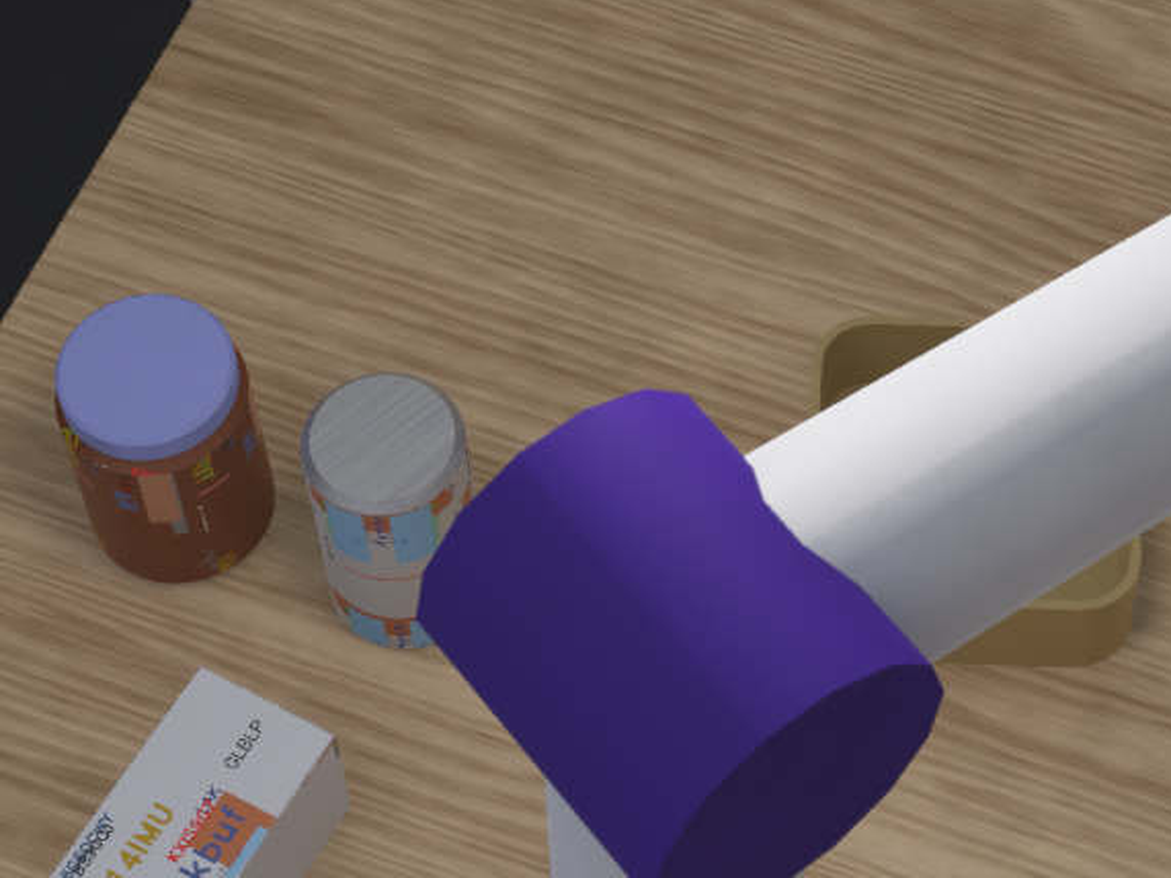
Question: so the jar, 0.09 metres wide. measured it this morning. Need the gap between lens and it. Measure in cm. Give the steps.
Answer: True size = 9.0 cm (as stated)
Edges: (75, 468), (254, 408)
Size in pixels = √((254 - 75)² + (468 - 408)²) = 189 px
Focal length ≈ 3710 px
Distance from the camera = focal length × true size / size in pixels = 3710 × 9.0 / 189 = 176.7 cm
